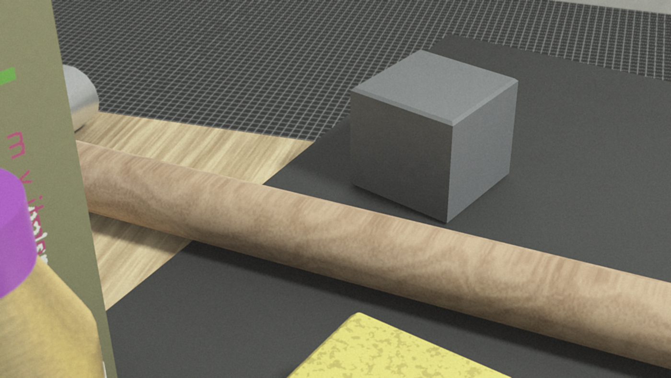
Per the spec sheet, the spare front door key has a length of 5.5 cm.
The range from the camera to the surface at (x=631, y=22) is 276 cm.
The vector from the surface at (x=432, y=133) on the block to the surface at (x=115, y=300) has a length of 12.4 cm.
